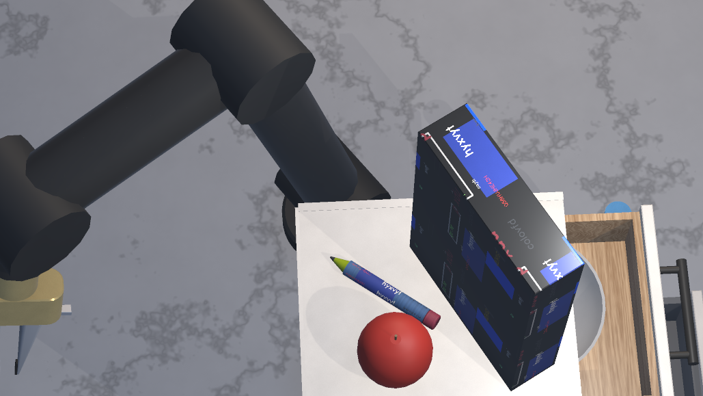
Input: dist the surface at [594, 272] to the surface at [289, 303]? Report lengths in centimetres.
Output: 55
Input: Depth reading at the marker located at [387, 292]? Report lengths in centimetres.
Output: 203
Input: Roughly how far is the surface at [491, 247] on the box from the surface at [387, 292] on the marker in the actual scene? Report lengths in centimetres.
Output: 26
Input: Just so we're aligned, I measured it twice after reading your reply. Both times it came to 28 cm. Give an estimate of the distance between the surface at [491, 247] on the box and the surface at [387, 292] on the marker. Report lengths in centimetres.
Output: 28
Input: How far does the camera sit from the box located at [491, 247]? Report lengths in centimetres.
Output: 191
